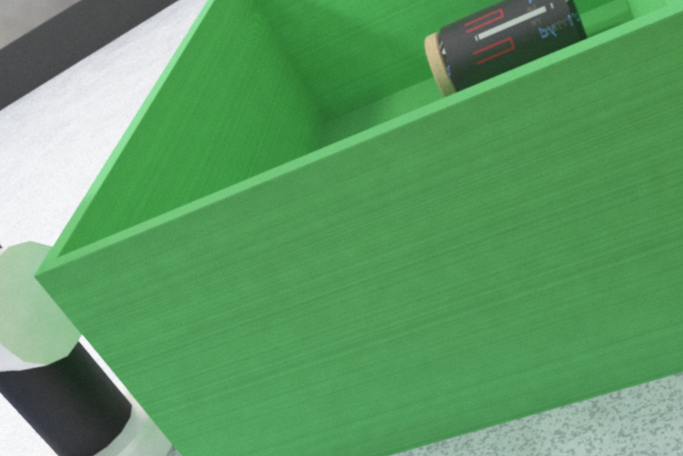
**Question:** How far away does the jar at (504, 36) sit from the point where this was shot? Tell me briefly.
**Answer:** Maybe 0.911m.

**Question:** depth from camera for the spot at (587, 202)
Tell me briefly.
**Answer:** About 0.495m from the camera.

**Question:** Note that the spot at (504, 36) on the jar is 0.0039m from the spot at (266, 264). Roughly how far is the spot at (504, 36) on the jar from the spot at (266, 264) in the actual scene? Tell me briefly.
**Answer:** 0.0039m can't be right. It looks like about 0.474m.

